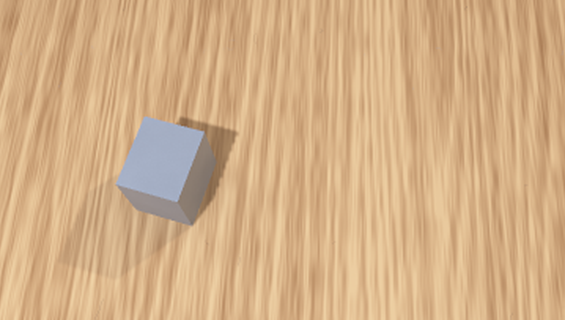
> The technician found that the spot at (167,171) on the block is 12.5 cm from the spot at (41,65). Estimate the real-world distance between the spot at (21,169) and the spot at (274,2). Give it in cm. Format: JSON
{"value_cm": 16.9}
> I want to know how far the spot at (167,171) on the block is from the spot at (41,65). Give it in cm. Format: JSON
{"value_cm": 12.5}
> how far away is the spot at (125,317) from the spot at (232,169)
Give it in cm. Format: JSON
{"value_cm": 9.1}
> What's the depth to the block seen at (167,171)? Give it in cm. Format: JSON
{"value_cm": 33}
